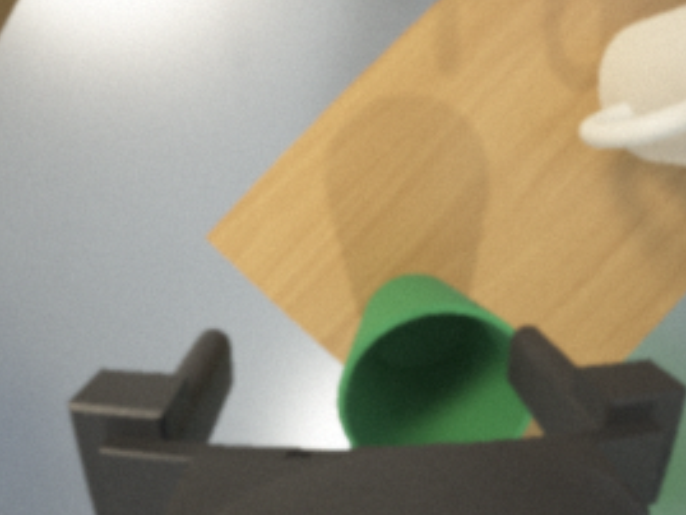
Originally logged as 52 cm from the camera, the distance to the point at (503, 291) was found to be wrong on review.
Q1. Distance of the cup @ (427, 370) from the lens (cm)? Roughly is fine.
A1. Maybe 26 cm.

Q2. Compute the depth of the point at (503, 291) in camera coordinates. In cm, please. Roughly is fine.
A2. It's roughly 26 cm from the lens.

